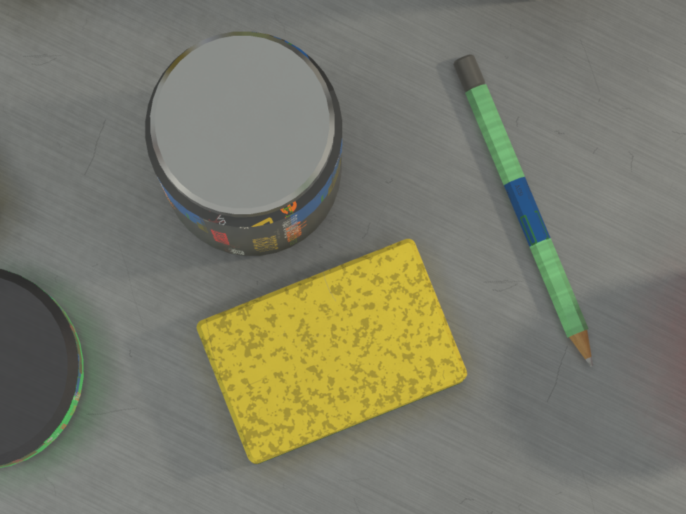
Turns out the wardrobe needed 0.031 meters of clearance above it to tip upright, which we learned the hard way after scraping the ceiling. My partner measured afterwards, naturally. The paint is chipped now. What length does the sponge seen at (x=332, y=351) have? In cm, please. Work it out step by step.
Depth ≈ 122.9 cm
Opposite edges: (223, 394), (441, 307)
Size in pixels = sqrt((441 - 223)^2 + (394 - 307)^2) = 235 px
Focal length ≈ 2920 px
Actual size = depth * size in pixels / focal length = 122.9 * 235 / 2920 = 9.9 cm
